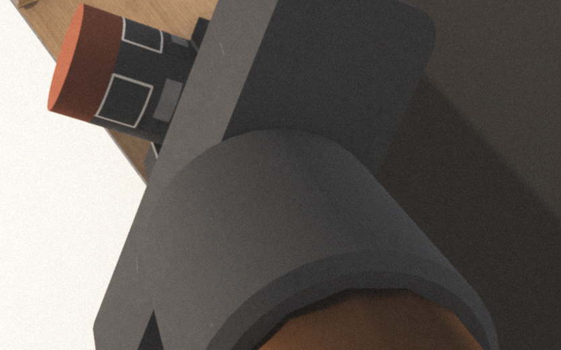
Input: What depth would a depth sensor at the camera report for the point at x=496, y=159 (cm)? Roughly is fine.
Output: 104cm
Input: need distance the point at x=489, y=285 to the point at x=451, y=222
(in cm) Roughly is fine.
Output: 11cm
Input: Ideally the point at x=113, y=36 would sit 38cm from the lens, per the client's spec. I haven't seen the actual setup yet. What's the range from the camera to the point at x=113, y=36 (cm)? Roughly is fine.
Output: 35cm
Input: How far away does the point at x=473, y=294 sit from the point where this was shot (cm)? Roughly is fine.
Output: 19cm
